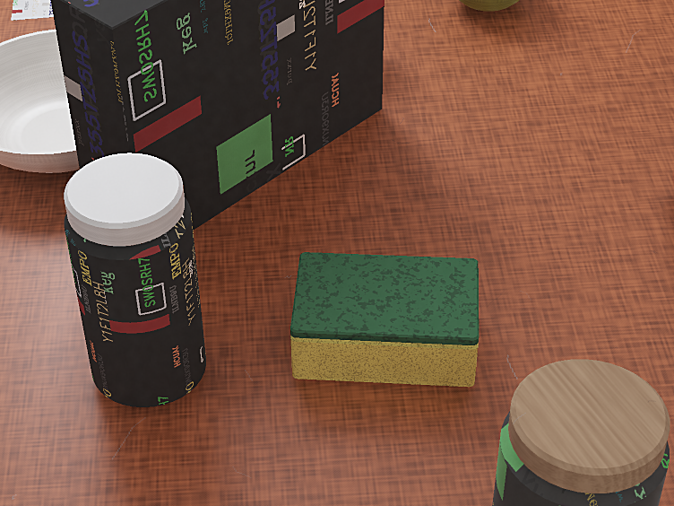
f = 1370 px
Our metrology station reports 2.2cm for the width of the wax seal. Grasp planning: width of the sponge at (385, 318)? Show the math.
Distance from the camera ≈ 74.7 cm
Opposite edges: (292, 315), (478, 322)
Size in the image = √((478 - 292)² + (322 - 315)²) = 186 px
Physical size = distance from the camera × size in the image / focal length = 74.7 × 186 / 1370 = 10.1 cm
